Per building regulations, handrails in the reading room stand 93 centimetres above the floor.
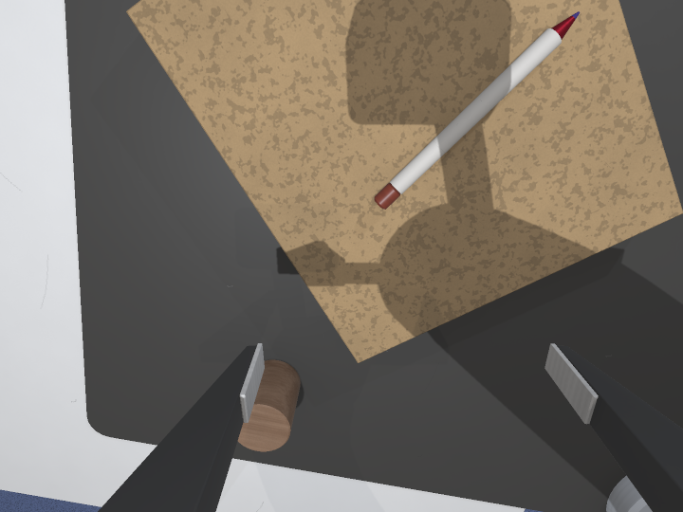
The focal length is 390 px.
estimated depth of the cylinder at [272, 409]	22.1 centimetres
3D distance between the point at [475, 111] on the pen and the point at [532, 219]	6.4 centimetres
